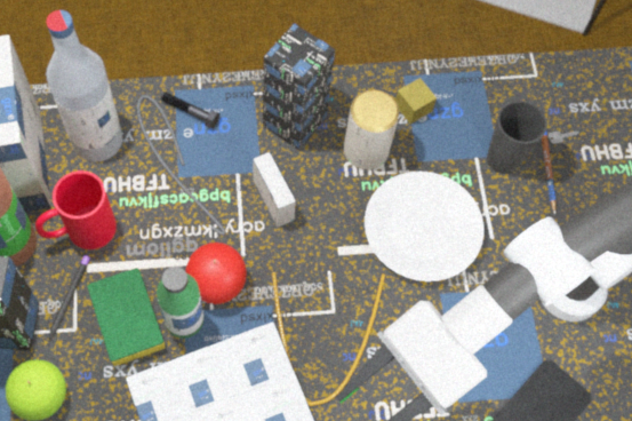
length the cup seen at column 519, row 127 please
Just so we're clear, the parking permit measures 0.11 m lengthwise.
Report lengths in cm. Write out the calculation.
Depth ≈ 133.1 cm
Edge pixels: (488, 164), (535, 105)
Size in pixels = √((535 − 488)² + (164 − 105)²) = 75 px
Focal length ≈ 940 px
Physical size = depth × size in pixels / focal length = 133.1 × 75 / 940 = 10.6 cm
